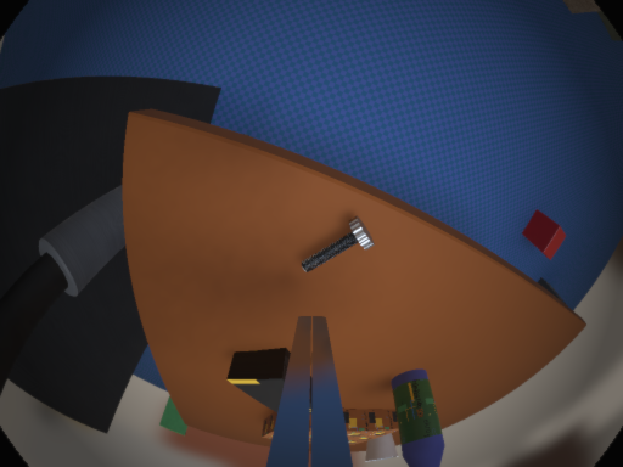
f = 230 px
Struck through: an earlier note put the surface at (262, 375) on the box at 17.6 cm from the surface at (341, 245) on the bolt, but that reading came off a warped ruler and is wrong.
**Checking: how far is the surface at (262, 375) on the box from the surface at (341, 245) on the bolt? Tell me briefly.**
Just about 14.9 cm.

